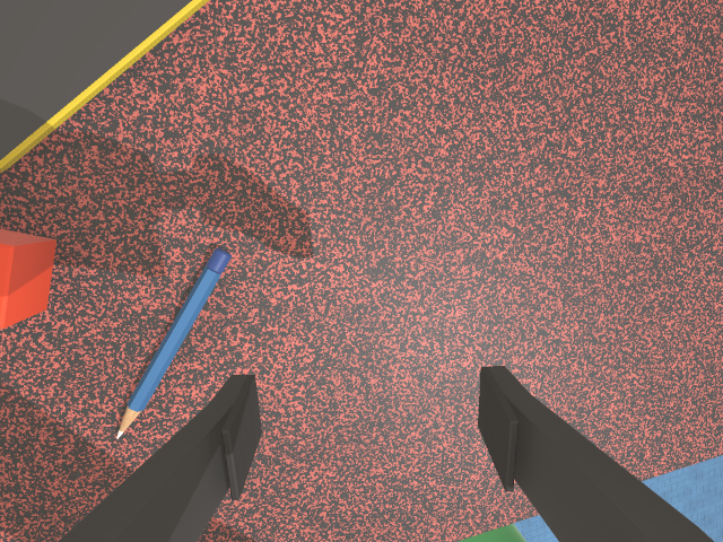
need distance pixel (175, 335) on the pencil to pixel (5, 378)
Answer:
3.6 inches.
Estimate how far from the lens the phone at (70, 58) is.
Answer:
7.8 inches.
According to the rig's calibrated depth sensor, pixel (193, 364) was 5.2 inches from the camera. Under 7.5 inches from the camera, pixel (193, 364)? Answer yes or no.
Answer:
Yes.
